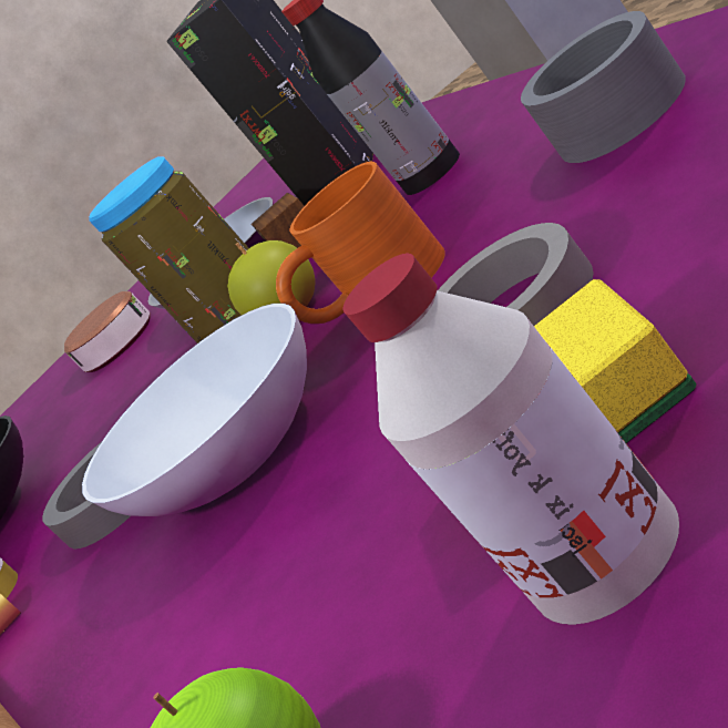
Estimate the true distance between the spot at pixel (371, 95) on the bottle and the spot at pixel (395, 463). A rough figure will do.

38 centimeters.

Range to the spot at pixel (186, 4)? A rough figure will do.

357 centimeters.

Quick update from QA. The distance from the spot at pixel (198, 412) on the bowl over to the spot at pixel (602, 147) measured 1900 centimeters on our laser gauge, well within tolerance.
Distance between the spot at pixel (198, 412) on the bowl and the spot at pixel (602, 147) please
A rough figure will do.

Roughly 32 centimeters. The 1900 centimeters figure must have the wrong number or unit.

